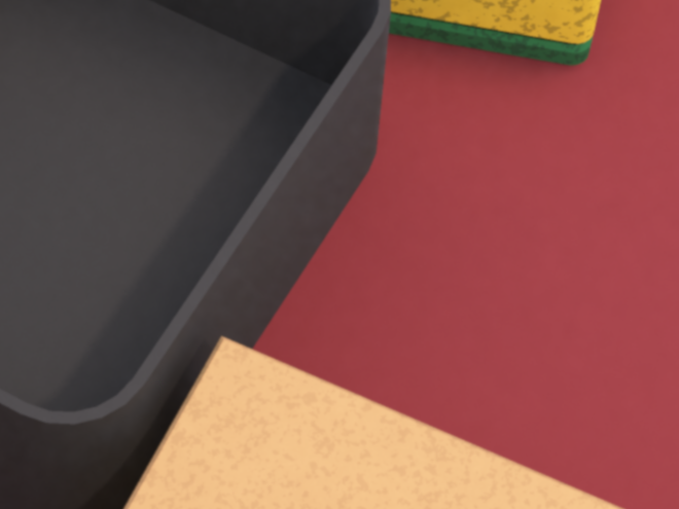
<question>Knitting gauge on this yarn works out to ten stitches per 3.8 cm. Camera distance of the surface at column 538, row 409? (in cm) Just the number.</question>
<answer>42.5</answer>
